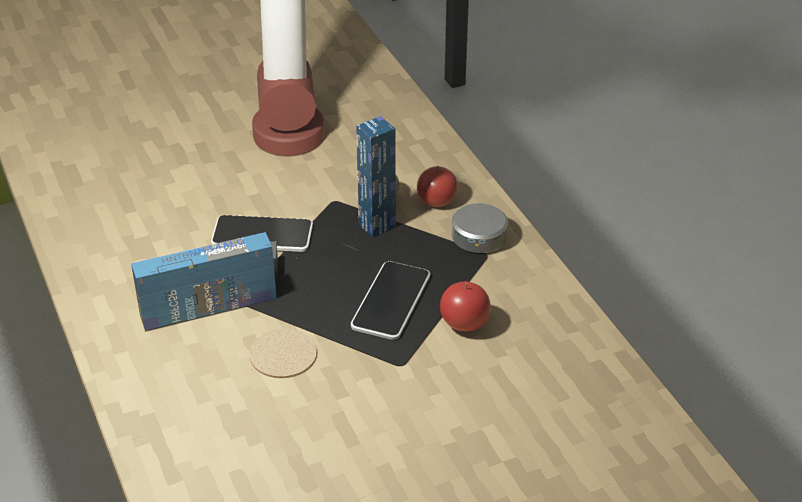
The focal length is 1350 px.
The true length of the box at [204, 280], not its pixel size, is 0.2 metres.
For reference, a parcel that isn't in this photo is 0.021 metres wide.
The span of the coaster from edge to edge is 0.1 metres.
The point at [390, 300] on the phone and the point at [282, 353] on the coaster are 0.2 metres apart.
